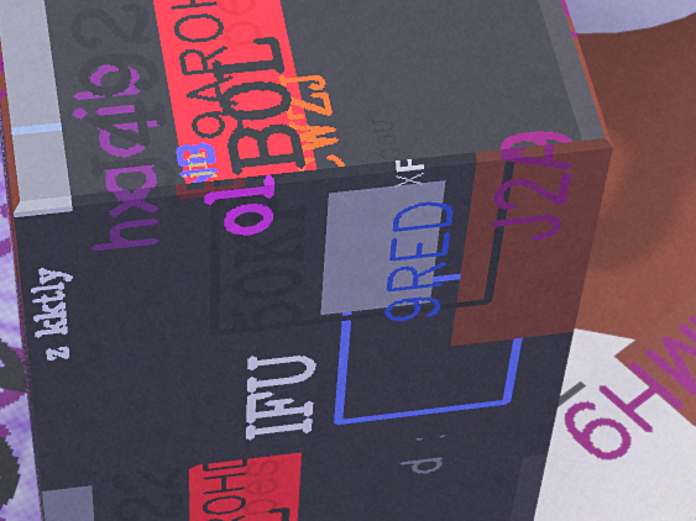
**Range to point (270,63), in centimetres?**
approximately 26 centimeters

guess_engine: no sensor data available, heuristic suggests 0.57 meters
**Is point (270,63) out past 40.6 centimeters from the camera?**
no

